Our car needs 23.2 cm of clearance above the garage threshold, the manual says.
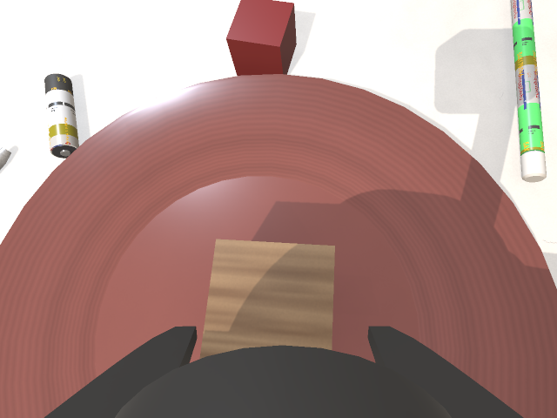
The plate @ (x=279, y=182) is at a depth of 18.9 cm.
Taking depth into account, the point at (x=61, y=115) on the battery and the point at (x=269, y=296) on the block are 16.4 cm apart.
